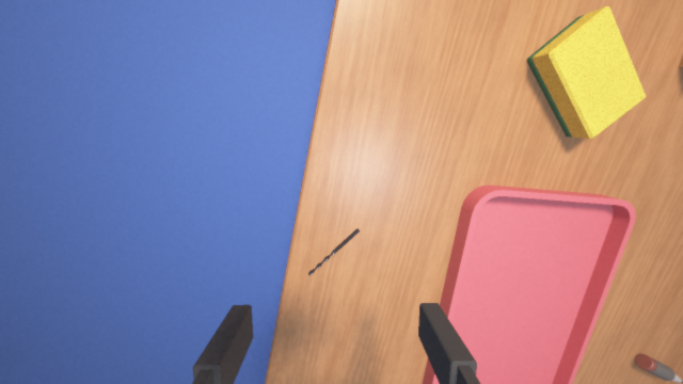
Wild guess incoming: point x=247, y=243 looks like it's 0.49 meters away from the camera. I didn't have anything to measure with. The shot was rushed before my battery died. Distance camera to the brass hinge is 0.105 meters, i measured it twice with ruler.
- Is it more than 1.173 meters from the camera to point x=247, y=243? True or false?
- False
